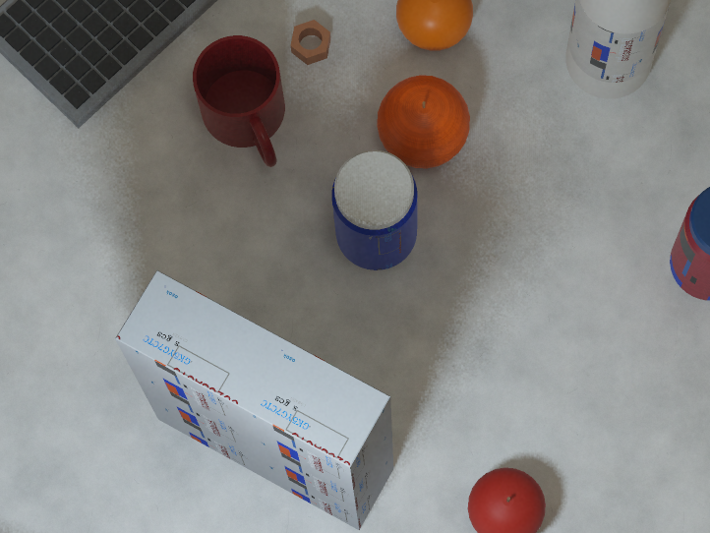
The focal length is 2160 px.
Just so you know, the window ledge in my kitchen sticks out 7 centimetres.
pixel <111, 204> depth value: 187 centimetres
